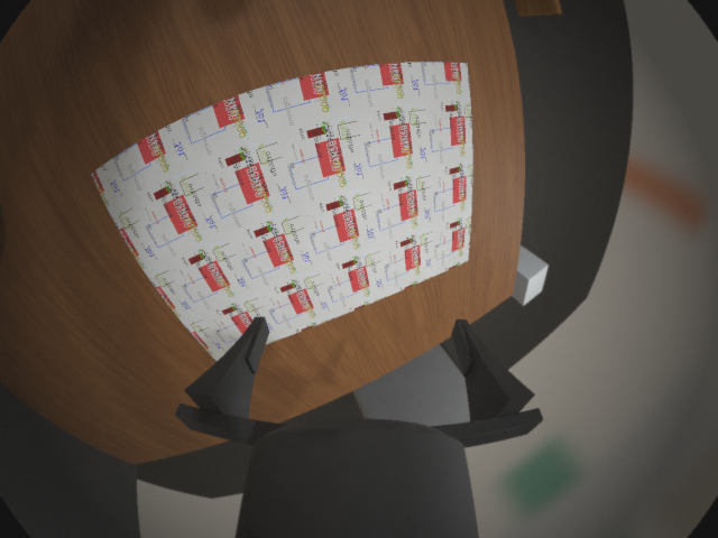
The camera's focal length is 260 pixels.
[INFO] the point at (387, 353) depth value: 33 cm
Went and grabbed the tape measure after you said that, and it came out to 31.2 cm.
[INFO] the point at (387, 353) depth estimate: 31.2 cm
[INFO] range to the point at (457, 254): 26 cm
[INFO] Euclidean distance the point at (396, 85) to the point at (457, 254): 17.4 cm
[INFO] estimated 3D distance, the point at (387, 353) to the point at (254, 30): 33.6 cm
